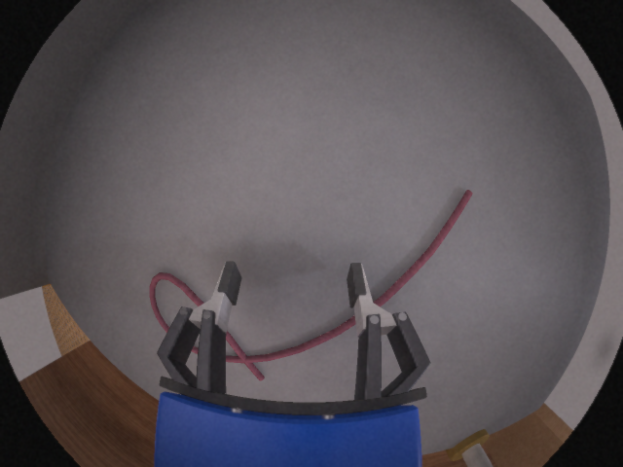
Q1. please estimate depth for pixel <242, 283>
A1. 14 centimetres.

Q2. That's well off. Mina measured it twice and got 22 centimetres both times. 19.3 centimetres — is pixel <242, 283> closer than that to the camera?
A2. No.

